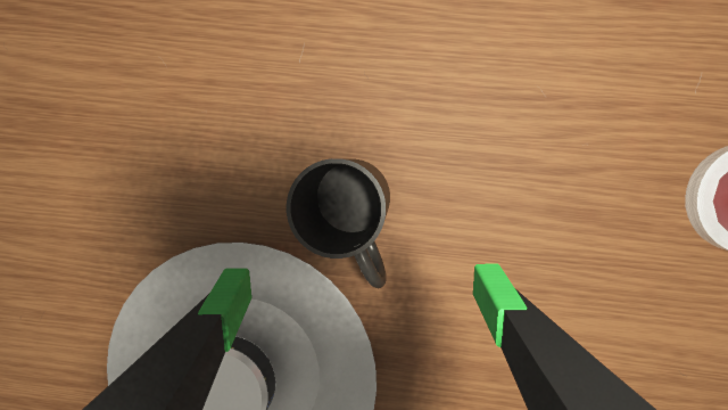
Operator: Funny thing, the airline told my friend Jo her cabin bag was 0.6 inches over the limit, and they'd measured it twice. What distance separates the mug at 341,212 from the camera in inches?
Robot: Approximately 17.1 inches
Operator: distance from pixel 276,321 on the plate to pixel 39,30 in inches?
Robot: Approximately 13.3 inches
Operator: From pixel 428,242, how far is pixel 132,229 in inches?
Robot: Approximately 10.6 inches
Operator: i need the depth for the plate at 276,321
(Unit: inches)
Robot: Approximately 17.6 inches
